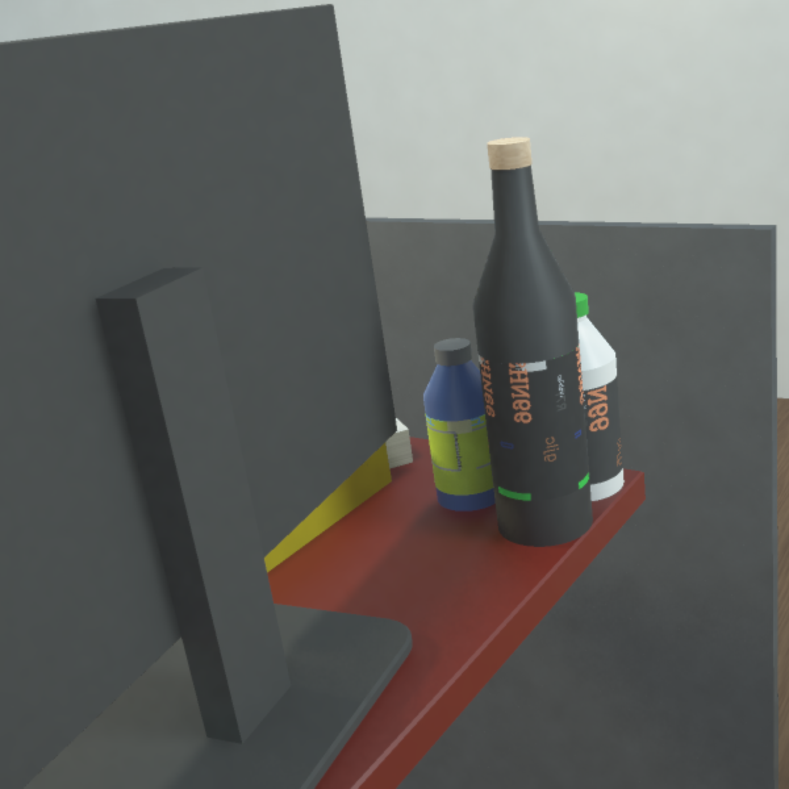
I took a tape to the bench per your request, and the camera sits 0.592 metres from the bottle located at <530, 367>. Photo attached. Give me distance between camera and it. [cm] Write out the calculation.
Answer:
Depth = 59.2 cm (your figure)
So the depth is 59.2 cm.
